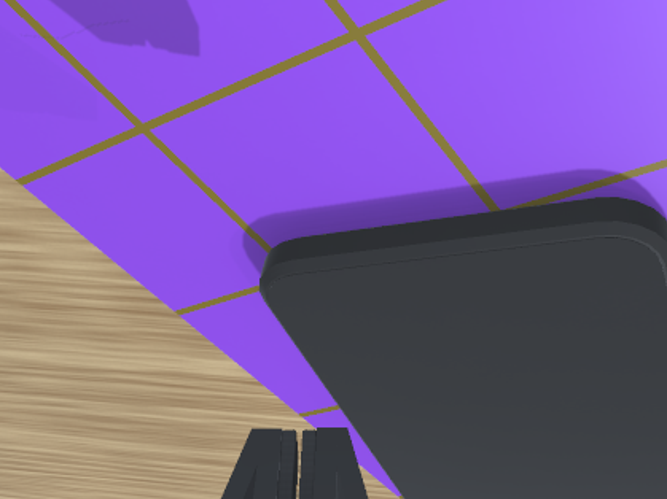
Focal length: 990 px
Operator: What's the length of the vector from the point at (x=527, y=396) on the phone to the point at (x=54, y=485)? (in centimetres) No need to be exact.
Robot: 15 cm
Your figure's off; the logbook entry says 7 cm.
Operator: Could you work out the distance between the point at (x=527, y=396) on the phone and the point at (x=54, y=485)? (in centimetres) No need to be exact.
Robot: 7 cm
